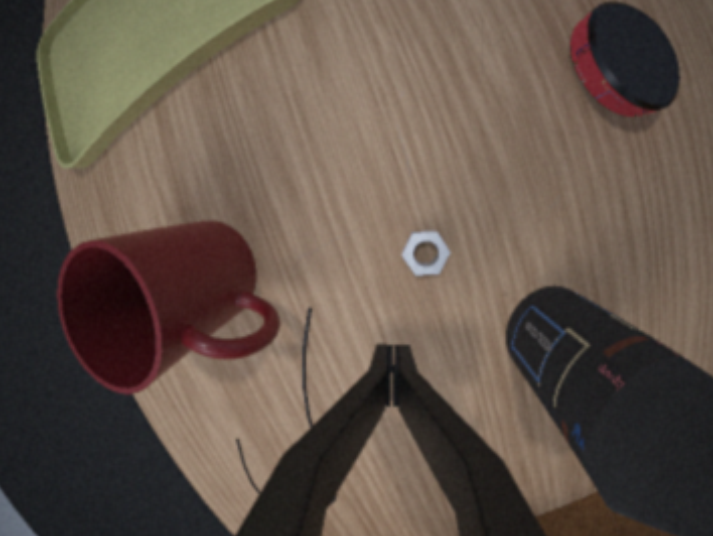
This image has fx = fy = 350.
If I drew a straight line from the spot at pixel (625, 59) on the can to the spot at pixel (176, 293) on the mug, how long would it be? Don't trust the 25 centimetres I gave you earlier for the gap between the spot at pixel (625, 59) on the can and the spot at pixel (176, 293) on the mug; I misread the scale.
29.1 centimetres.
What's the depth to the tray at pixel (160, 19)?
20.7 centimetres.
